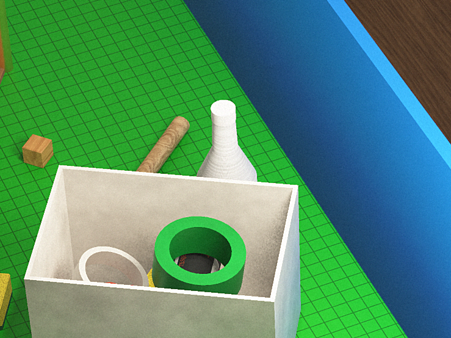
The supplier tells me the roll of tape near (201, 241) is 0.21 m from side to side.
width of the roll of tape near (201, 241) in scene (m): 0.21
